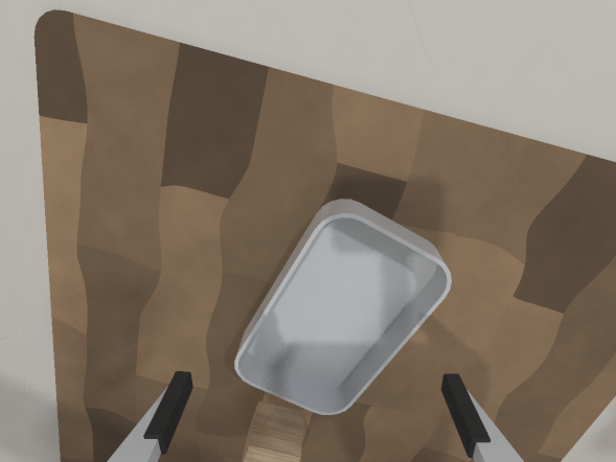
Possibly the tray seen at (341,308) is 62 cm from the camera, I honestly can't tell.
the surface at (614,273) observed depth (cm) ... 24
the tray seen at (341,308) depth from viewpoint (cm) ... 26
